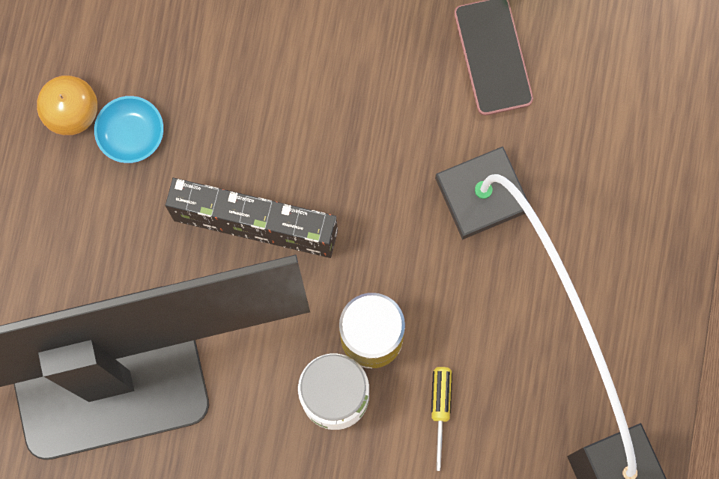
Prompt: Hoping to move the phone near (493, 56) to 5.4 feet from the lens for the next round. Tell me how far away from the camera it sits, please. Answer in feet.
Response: 6.5 feet

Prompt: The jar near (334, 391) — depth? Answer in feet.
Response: 5.9 feet

